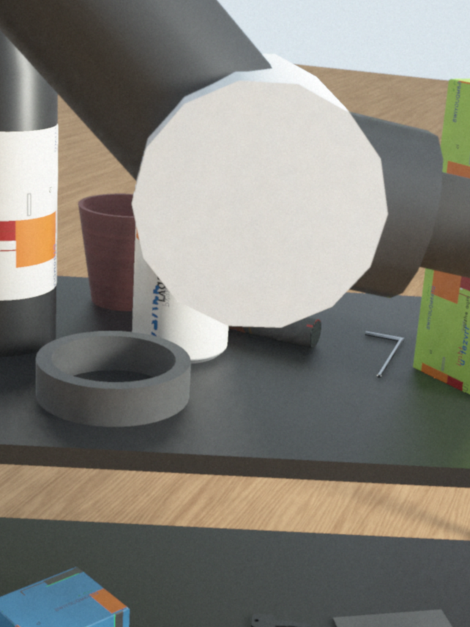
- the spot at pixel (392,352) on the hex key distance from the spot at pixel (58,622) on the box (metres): 0.309
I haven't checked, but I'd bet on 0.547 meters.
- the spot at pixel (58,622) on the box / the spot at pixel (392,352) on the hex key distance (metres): 0.309
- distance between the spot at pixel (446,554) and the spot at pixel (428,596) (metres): 0.072
